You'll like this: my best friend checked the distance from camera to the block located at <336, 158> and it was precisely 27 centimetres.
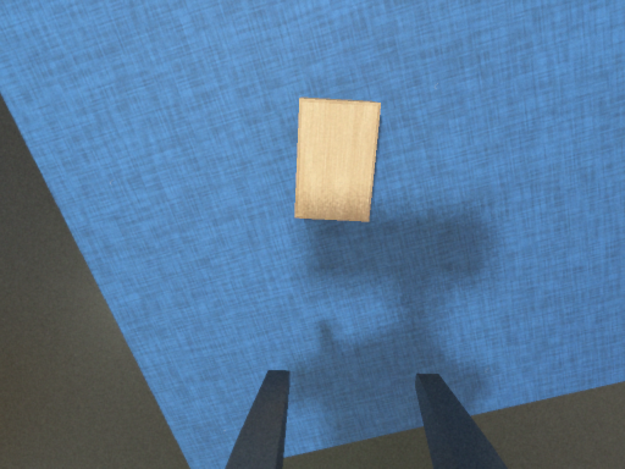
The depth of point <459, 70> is 29.7 centimetres.
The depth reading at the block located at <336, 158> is 27 centimetres.
